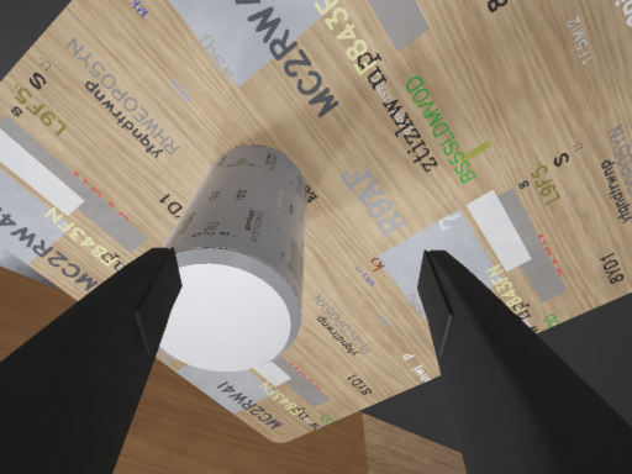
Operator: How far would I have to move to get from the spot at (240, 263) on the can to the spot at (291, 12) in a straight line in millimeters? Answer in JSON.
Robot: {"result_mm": 142}
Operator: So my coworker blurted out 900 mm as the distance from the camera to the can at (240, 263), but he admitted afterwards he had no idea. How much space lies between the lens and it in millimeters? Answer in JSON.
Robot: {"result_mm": 143}
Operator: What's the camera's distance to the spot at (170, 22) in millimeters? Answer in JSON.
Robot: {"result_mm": 209}
